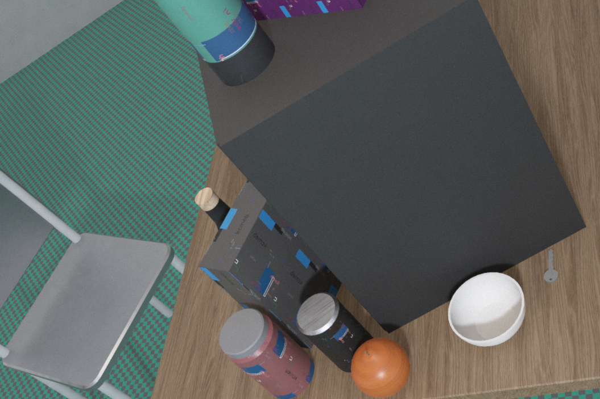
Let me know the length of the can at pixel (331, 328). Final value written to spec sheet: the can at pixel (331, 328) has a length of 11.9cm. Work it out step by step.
True span ≈ 11.9 cm (your figure)
Answer: 11.9 cm
